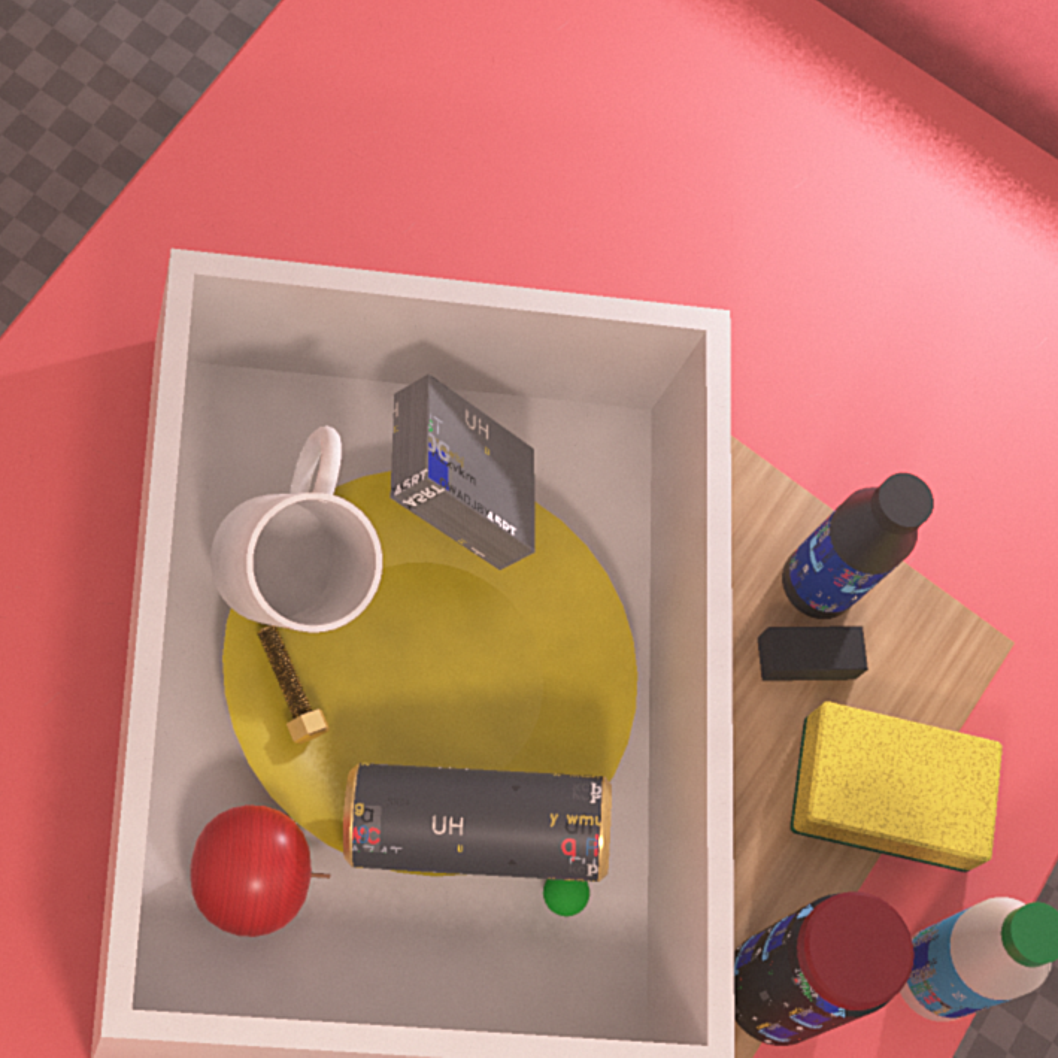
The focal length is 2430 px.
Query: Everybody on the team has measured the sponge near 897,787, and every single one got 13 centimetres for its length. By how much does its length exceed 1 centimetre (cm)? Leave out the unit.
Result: 12
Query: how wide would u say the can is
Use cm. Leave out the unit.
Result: 6
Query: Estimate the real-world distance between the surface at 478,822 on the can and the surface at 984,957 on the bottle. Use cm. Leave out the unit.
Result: 31
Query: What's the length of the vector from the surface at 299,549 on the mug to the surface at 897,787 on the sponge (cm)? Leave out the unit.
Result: 41
